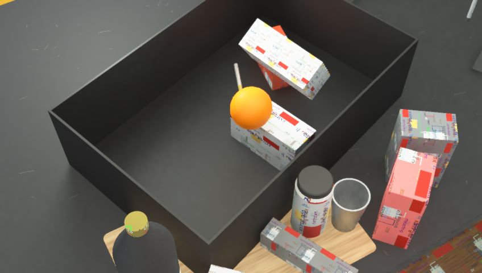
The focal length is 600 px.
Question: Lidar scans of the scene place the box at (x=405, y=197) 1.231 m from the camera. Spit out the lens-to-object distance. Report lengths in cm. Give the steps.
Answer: Distance = 123.1 cm (your figure)
So the depth is 123.1 cm.
